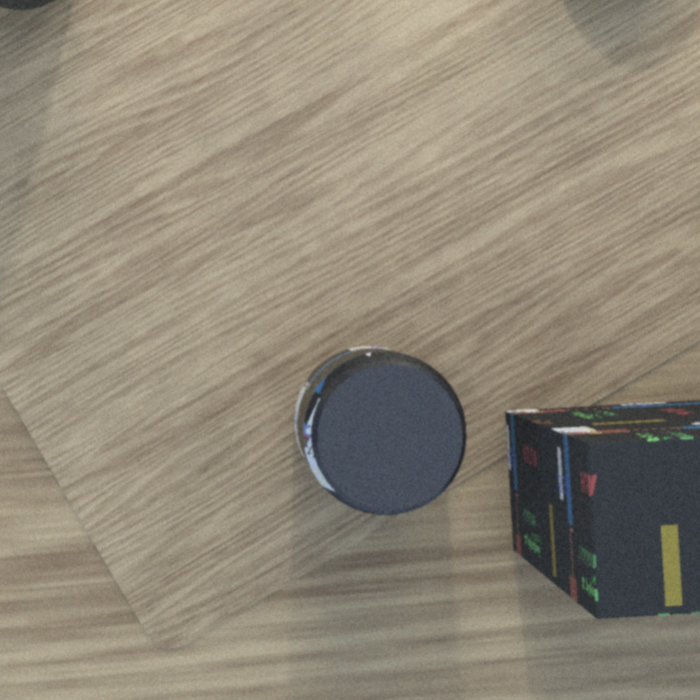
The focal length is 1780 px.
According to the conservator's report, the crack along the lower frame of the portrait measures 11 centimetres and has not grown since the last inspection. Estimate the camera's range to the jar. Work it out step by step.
Real size ≈ 7.4 cm
Edge pixels: (295, 430), (465, 430)
Size in the image = 465 - 295 = 170 px
Depth = focal length * real size / size in the image = 1780 * 7.4 / 170 = 77.5 cm
